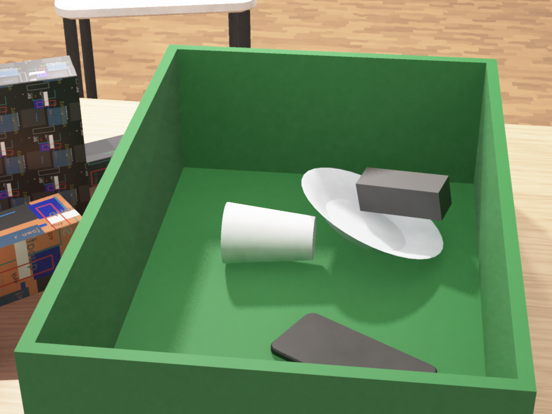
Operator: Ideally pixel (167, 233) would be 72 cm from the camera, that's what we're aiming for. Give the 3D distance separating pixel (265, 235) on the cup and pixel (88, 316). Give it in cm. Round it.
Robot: 26 cm.
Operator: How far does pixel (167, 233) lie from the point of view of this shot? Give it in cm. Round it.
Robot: 130 cm.
